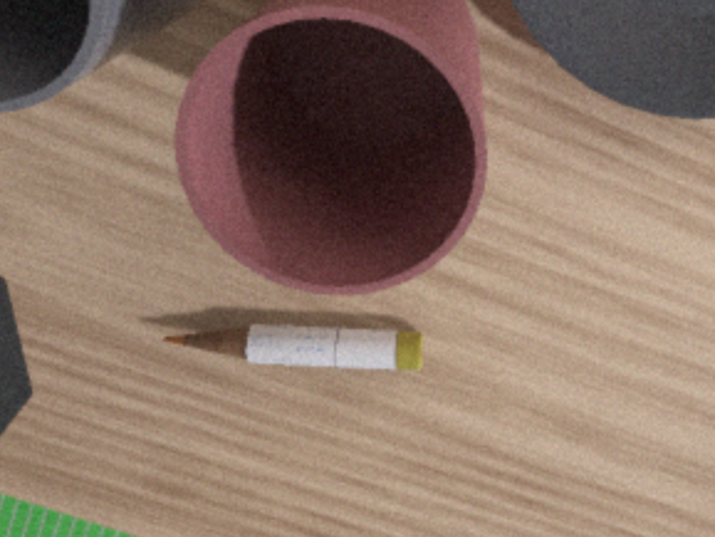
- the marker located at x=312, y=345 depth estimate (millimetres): 353
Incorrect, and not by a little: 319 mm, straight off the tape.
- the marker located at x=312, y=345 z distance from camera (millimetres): 319
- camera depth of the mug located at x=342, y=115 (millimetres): 277
